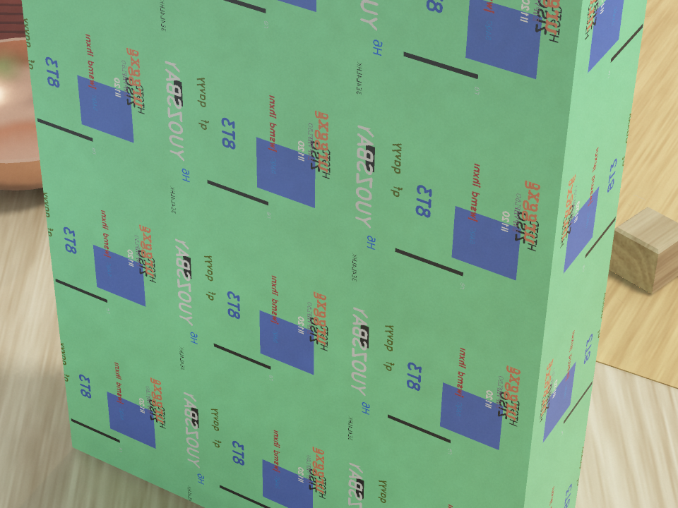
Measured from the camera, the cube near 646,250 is 0.802 metres away.
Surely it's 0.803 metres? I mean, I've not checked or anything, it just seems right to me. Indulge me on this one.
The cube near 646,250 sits 0.802 metres from the camera.
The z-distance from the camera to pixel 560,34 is 0.483 metres.
